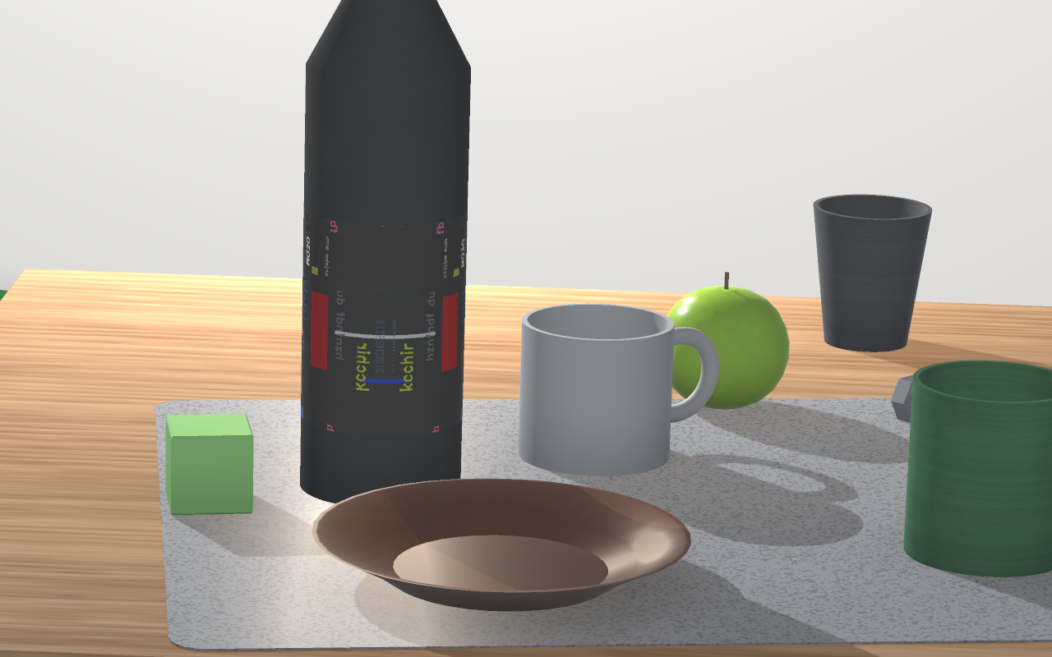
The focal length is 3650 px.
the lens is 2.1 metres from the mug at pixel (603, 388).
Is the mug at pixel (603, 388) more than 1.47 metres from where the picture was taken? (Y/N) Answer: Y
